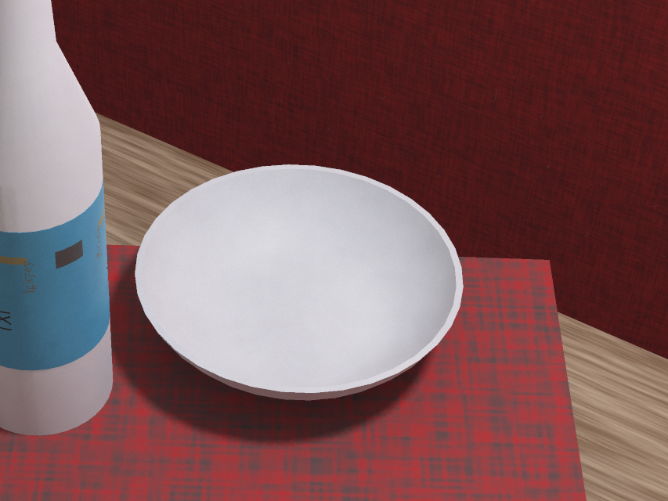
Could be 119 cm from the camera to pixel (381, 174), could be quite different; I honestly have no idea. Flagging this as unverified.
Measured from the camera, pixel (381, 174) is 127 cm away.
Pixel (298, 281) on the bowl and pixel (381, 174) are 52 cm apart.
